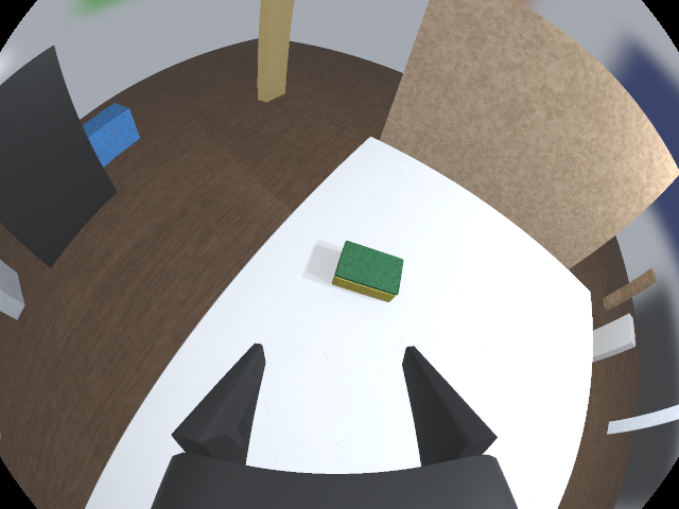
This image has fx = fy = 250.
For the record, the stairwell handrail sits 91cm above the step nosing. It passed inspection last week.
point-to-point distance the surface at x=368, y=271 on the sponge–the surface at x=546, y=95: 61cm
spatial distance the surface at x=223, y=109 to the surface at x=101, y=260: 178cm
